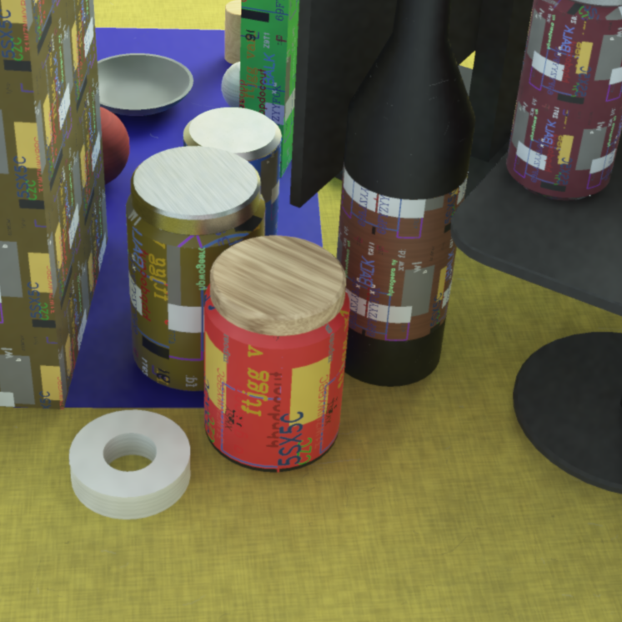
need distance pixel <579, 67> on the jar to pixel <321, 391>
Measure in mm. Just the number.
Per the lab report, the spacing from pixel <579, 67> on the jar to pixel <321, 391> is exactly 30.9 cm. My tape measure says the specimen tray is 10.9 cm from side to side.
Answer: 309
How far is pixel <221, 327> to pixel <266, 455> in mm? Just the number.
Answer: 122
